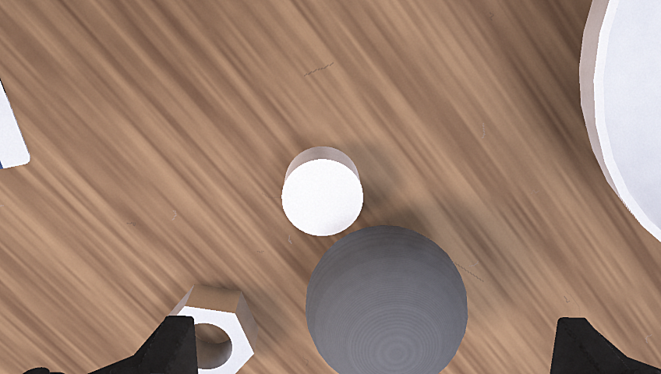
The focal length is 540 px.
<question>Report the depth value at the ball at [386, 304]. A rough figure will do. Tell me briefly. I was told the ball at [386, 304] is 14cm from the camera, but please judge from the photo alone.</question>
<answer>19cm, roughly.</answer>
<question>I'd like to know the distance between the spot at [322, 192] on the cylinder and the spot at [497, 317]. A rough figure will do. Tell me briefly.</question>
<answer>About 12cm.</answer>
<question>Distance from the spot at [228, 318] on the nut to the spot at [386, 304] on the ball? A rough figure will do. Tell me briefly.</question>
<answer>Roughly 8cm.</answer>
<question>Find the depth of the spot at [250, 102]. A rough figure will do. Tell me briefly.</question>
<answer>The spot at [250, 102] sits about 23cm away.</answer>
